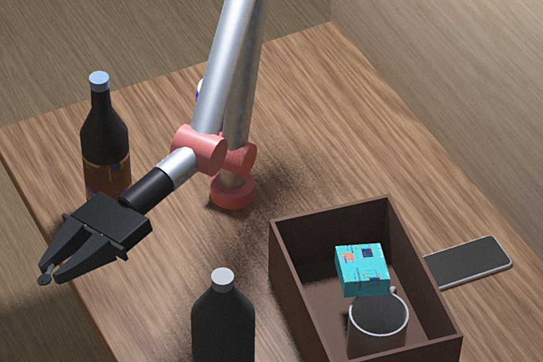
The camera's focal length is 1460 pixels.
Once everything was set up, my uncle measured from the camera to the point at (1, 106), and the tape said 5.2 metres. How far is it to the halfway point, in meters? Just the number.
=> 2.6
